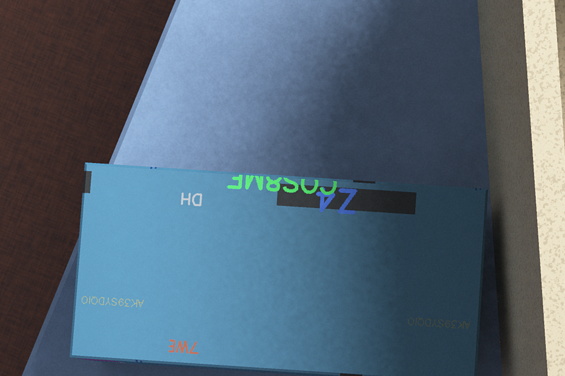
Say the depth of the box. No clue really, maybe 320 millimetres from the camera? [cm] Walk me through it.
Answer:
Real size ≈ 6.4 cm
Edges: (272, 373), (285, 176)
Size in pixels = √((285 − 272)² + (373 − 176)²) = 197 px
Focal length ≈ 2190 px
Distance from the camera = focal length × real size / size in pixels = 2190 × 6.4 / 197 = 71.1 cm
